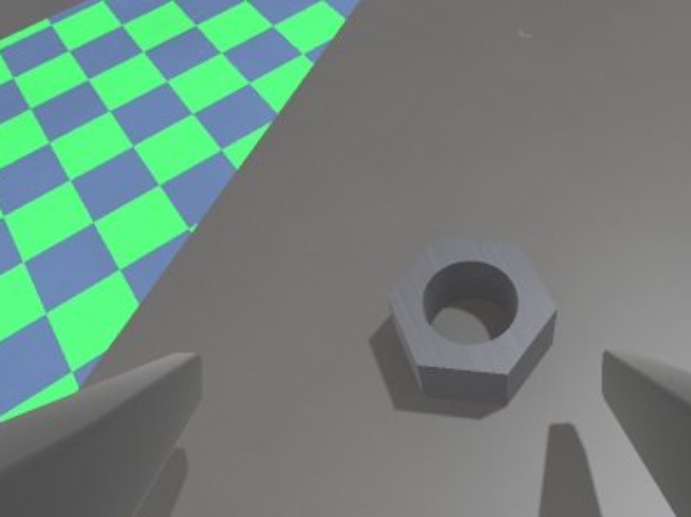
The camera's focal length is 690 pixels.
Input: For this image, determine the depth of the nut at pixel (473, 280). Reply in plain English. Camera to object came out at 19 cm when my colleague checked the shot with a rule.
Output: The answer is 19 cm.
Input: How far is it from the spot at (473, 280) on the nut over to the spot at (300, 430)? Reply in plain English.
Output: It comes to 6.2 cm.
